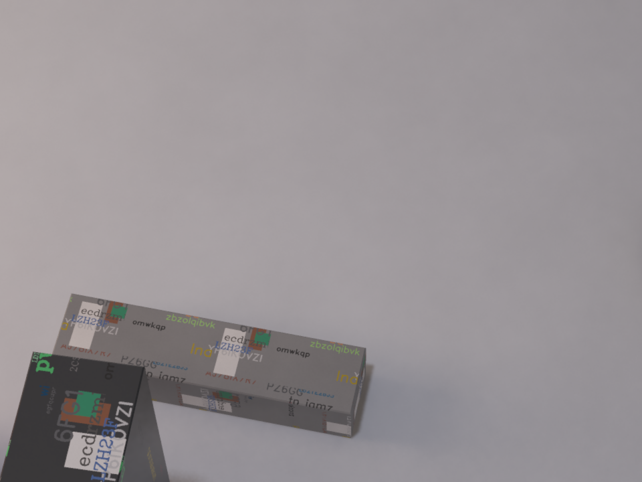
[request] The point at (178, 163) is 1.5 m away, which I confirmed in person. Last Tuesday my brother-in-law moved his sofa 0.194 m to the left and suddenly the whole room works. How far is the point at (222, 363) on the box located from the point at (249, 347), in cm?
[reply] 2.4 centimetres
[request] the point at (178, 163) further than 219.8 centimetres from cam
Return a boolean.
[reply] False
